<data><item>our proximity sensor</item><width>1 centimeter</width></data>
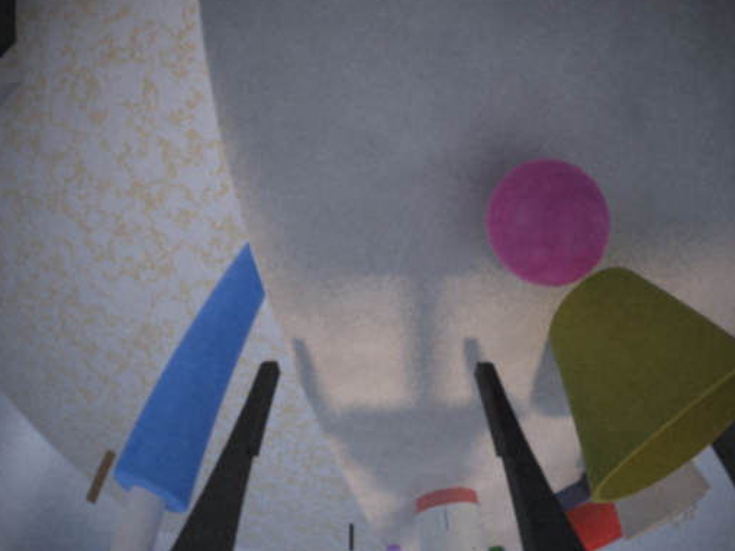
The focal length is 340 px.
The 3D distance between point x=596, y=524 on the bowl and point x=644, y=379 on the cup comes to 38.6 centimeters.
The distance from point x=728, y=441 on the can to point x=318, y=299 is 28.1 centimeters.
